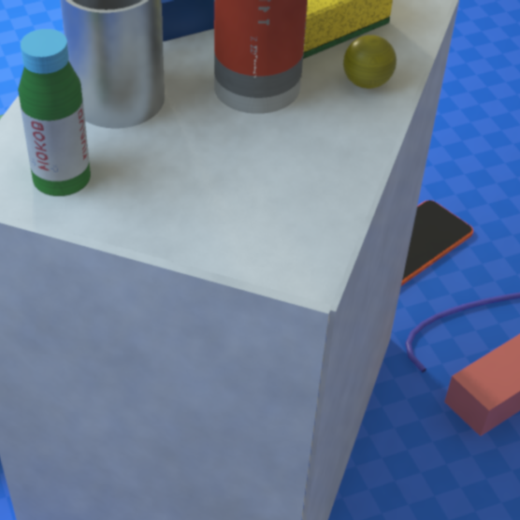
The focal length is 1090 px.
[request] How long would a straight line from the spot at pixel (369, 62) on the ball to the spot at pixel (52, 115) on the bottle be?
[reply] 25 cm.
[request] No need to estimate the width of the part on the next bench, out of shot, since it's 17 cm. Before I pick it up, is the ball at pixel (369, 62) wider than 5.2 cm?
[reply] No.
